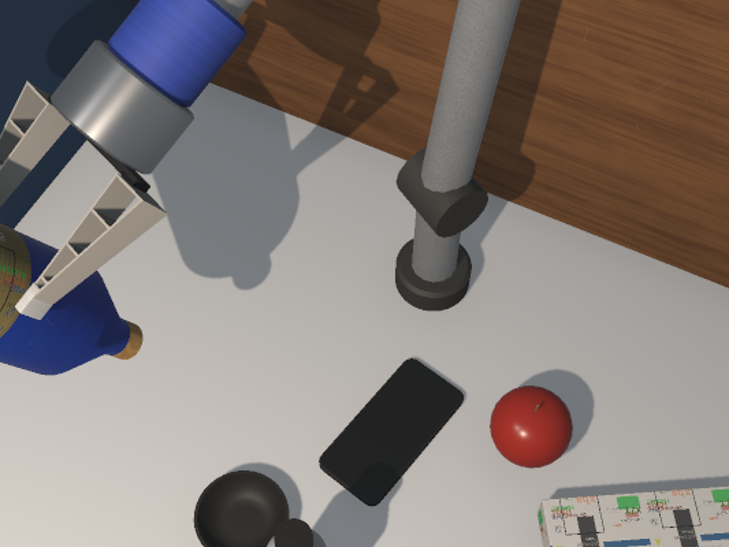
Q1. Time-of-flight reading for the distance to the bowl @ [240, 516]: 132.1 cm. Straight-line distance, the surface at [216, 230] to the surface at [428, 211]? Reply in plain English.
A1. Straight line: 38.3 cm.

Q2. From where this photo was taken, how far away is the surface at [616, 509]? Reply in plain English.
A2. Depth: 128.6 cm.

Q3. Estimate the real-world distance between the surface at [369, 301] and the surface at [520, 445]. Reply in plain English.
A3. It comes to 30.7 cm.

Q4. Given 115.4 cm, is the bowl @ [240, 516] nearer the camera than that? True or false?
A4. False

